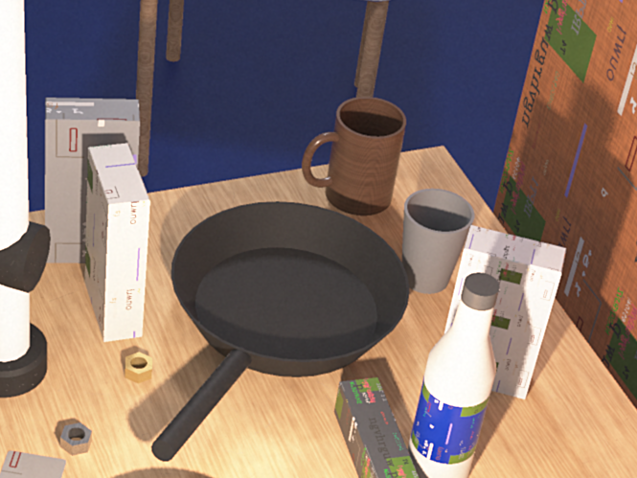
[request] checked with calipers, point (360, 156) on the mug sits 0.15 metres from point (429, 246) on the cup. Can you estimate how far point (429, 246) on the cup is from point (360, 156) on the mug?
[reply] 0.15 metres
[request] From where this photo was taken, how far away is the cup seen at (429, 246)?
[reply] 1.65 metres
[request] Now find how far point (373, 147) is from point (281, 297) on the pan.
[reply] 0.2 metres
